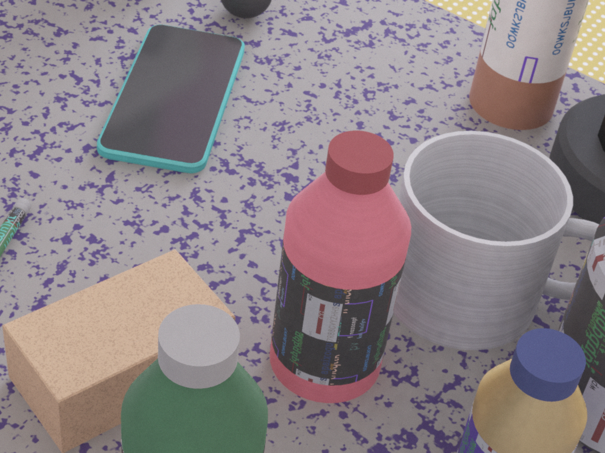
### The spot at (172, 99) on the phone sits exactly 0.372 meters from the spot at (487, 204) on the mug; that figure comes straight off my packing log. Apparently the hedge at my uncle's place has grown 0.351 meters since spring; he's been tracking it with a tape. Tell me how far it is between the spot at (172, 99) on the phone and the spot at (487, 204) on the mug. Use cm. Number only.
37.2

